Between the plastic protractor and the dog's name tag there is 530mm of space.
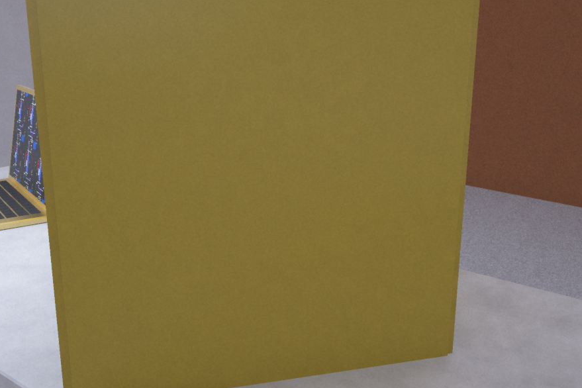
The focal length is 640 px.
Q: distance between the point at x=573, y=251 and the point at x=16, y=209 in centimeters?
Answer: 286.1
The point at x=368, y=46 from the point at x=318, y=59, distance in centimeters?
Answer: 4.6
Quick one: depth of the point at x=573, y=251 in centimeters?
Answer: 321.4
